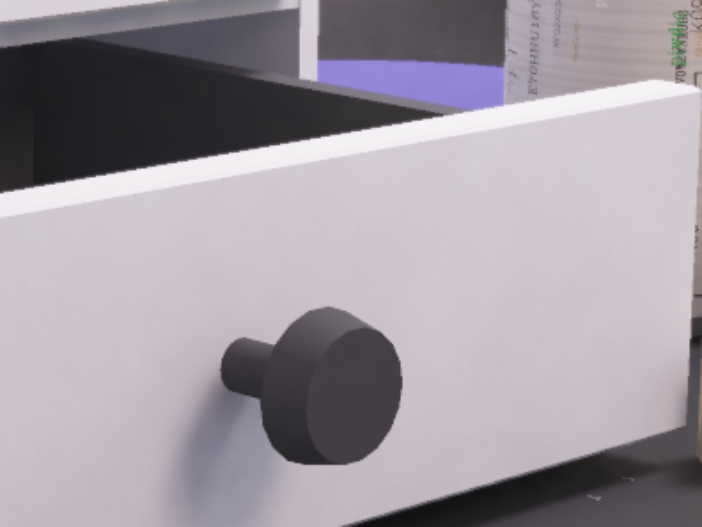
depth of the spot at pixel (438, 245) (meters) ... 0.615
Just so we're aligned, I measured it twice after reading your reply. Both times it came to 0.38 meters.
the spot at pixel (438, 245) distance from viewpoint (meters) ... 0.38
